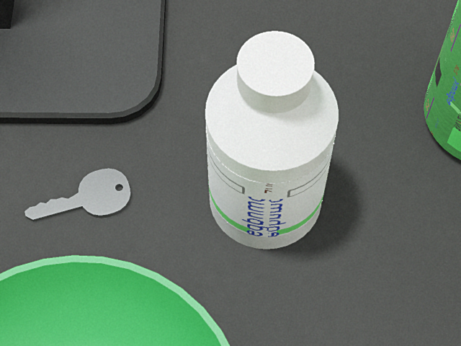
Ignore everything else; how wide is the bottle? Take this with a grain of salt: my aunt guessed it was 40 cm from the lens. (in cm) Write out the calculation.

Distance: about 39.1 cm
Endpoints: (206, 127), (331, 152)
Apparent size = sqrt((331 - 206)^2 + (152 - 127)^2) = 127 px
Focal length: about 930 px
True size = distance * apparent size / focal length = 39.1 * 127 / 930 = 5.3 cm
